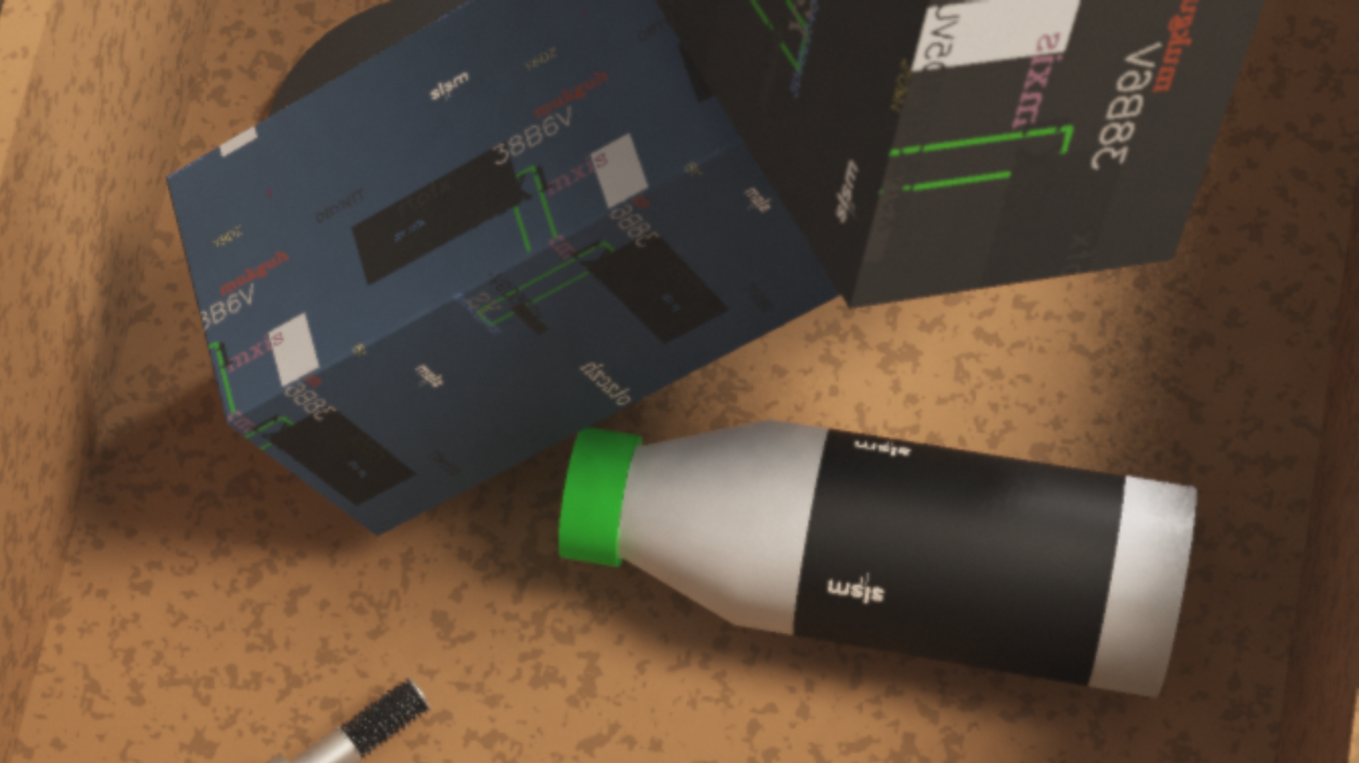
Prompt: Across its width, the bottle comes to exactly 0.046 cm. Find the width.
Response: Roughly 0.046m. The 0.046 cm figure must have the wrong number or unit.

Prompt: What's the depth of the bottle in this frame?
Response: roughly 0.676m

